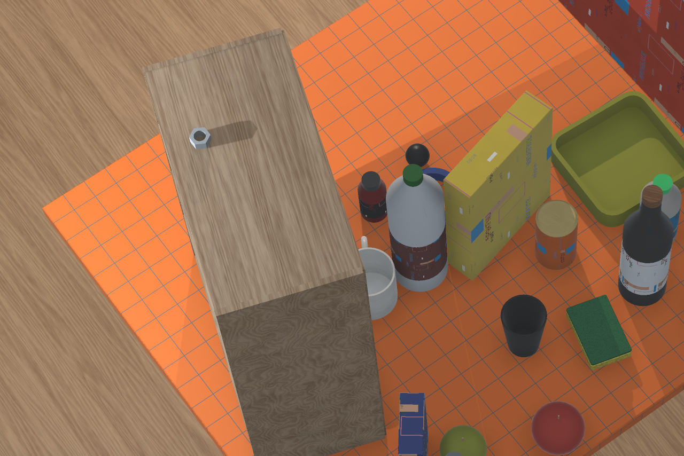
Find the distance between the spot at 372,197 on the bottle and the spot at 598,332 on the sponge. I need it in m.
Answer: 0.42 meters
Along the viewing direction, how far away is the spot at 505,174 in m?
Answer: 3.37 meters
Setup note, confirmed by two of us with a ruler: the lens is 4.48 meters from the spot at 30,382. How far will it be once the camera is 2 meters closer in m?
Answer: 2.48 meters
